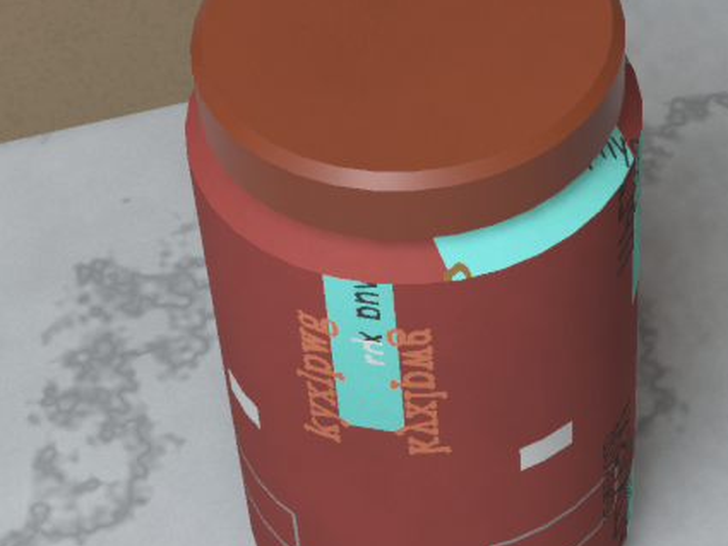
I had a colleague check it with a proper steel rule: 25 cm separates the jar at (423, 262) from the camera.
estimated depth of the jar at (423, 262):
25 cm
